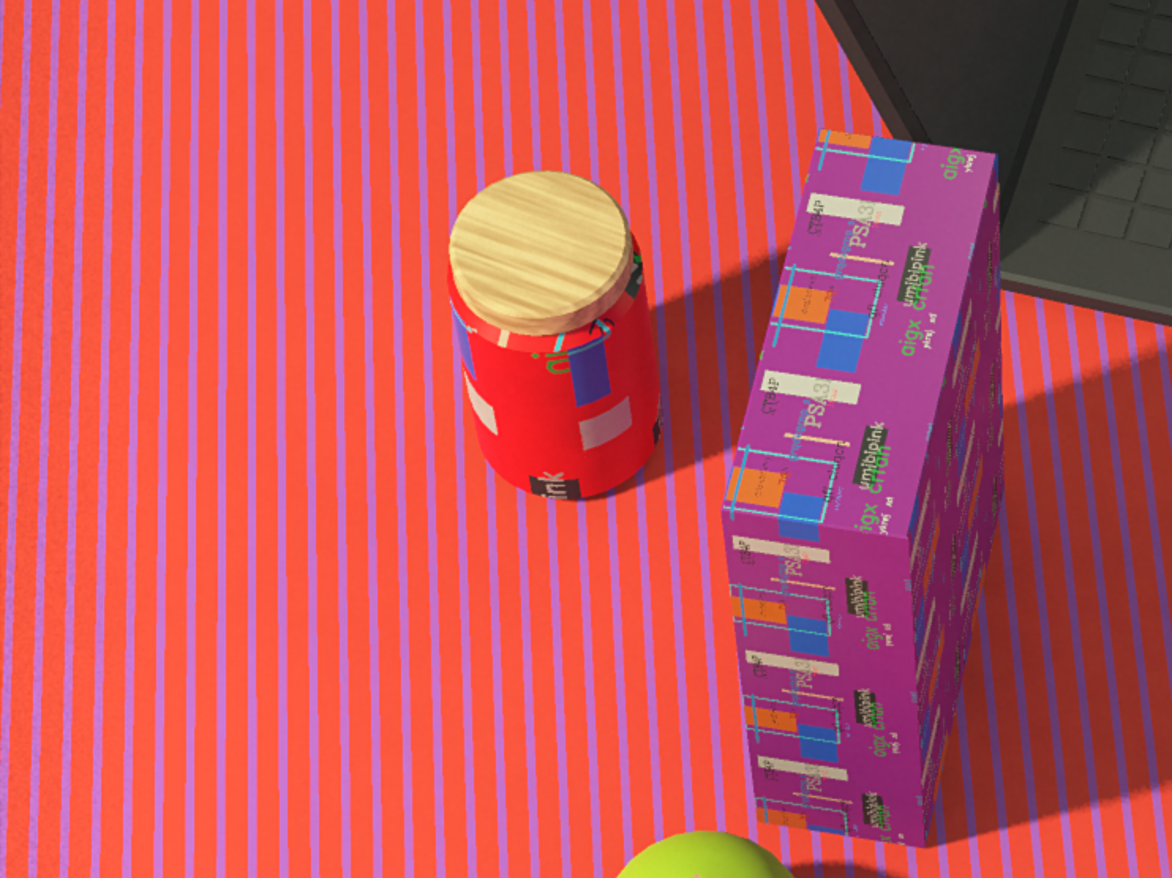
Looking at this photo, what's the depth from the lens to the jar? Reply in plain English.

Maybe 168 centimetres.

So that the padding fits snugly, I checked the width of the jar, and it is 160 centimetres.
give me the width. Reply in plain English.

I think there's been a mix-up: it looks like 7 centimetres, not 160 centimetres.

